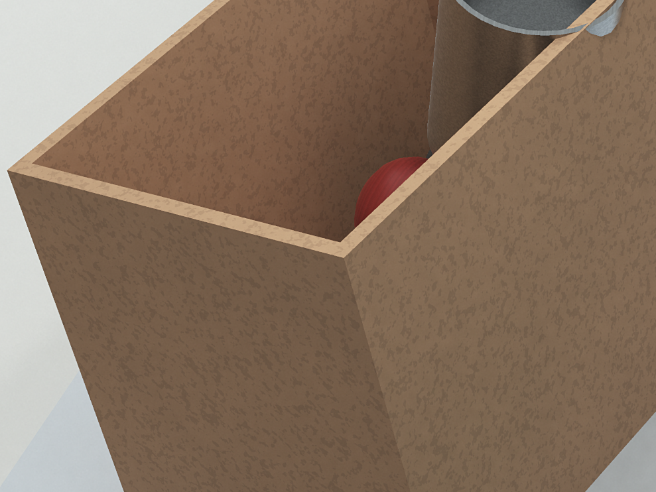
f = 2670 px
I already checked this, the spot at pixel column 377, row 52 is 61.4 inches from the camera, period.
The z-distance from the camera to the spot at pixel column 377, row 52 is 61.4 inches.
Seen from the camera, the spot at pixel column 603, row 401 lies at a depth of 56.1 inches.
